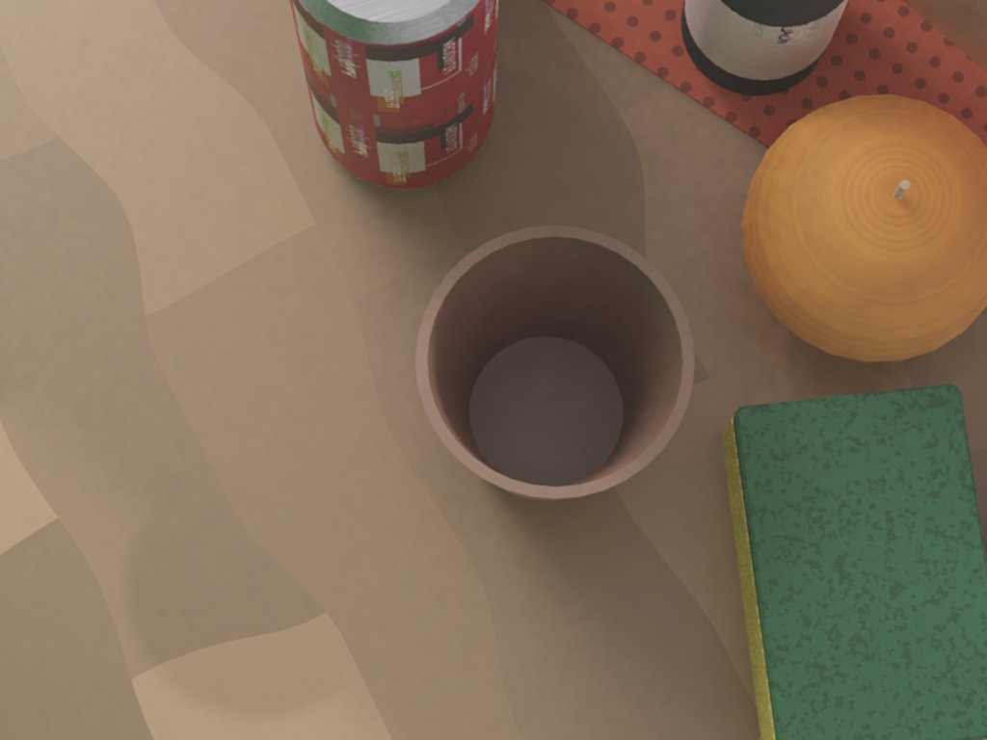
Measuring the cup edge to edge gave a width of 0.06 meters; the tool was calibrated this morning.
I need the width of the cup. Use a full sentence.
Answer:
For the cup, the width is 0.06 meters.
